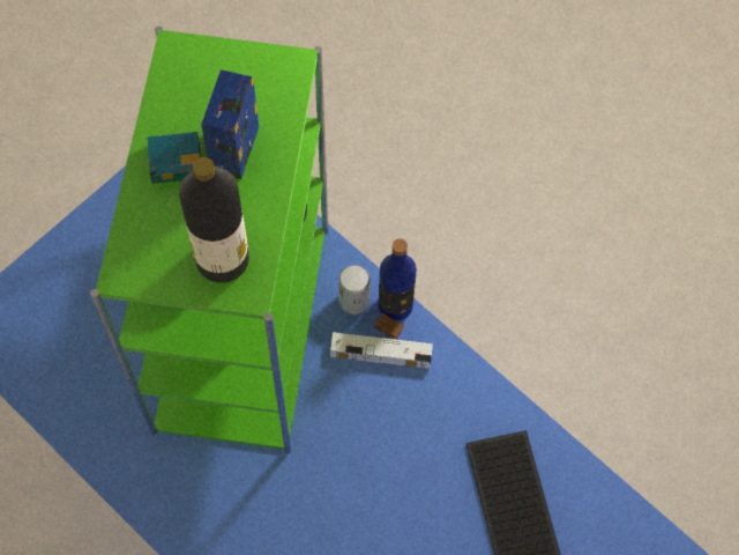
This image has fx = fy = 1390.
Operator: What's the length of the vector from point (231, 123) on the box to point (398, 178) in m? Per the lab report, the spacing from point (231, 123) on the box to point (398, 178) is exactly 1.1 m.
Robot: 1.1
